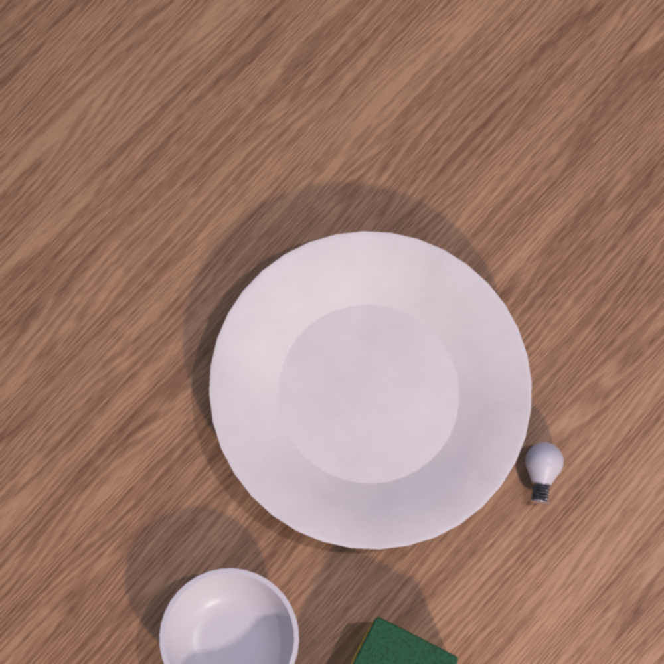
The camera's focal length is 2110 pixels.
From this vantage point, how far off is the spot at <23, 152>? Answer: 1.37 m
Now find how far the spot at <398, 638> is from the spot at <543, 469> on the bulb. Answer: 0.14 m
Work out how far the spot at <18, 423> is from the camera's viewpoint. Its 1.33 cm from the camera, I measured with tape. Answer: 1.33 cm can't be right. It looks like about 1.33 m.
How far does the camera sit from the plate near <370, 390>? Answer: 1.34 m
